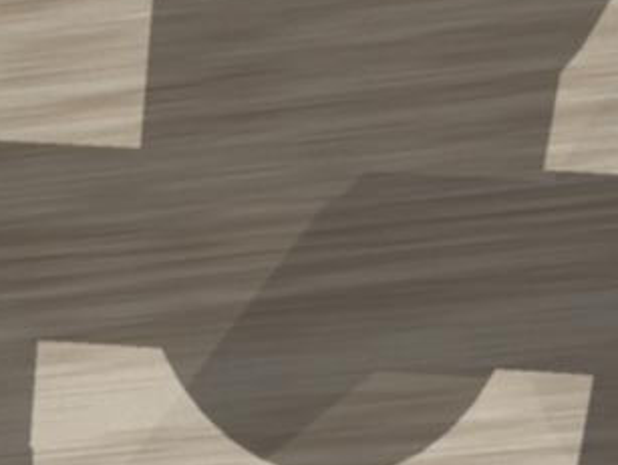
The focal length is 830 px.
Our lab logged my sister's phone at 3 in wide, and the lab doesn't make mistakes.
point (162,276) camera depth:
5 in.
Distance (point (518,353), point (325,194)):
1.5 in.
